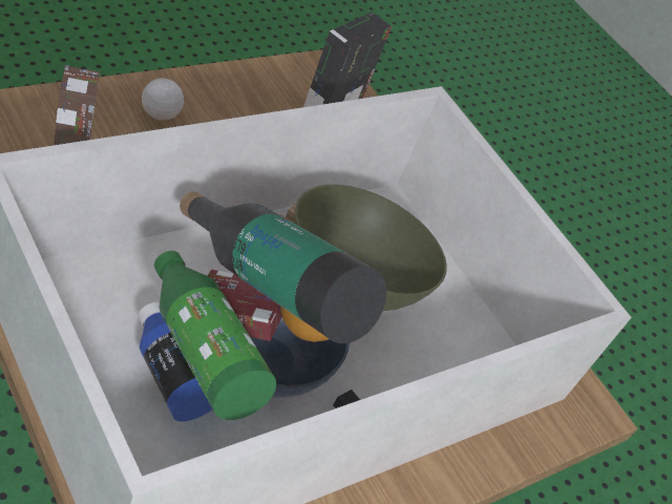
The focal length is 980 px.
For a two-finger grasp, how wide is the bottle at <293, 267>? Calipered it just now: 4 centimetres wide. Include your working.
Actual span ≈ 4.0 cm (your figure)
No estimate is needed, so the answer is 4.0 cm.
